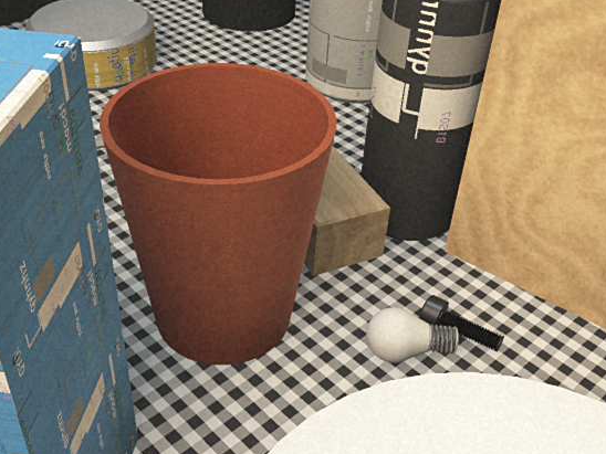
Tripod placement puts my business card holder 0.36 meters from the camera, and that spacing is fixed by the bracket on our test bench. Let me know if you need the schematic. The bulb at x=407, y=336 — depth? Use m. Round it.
0.3 meters

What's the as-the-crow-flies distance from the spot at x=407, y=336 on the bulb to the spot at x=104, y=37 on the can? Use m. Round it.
0.29 meters

